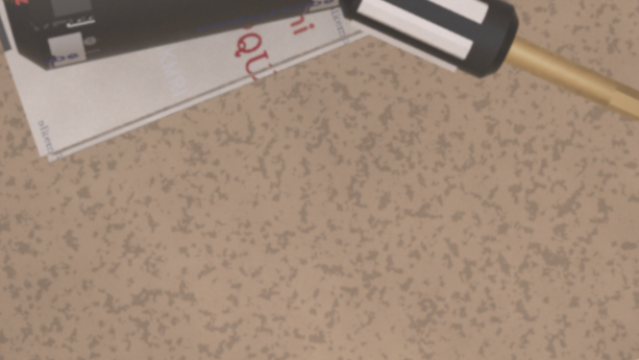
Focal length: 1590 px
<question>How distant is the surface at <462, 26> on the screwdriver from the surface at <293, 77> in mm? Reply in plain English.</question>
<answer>approx 100 mm</answer>
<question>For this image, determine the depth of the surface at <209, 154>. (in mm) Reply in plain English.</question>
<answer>493 mm.</answer>
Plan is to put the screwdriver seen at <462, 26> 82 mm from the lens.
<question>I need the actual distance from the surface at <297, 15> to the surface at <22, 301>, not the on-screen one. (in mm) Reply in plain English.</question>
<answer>approx 130 mm</answer>
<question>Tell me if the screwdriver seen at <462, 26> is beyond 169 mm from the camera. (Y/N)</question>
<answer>Y</answer>
